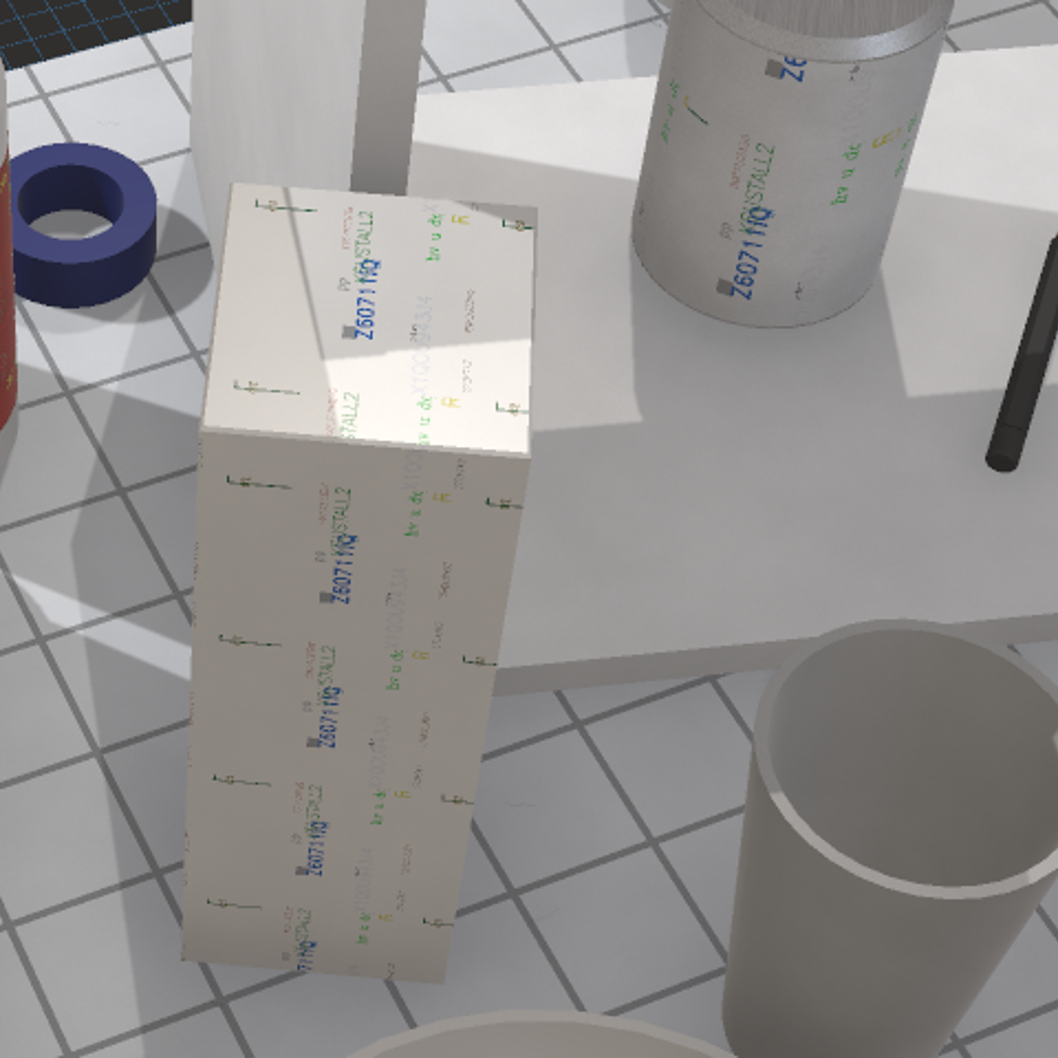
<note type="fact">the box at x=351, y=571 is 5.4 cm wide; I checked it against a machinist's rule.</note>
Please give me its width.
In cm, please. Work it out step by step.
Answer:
Actual size = 5.4 cm (your figure)
So the width is 5.4 cm.
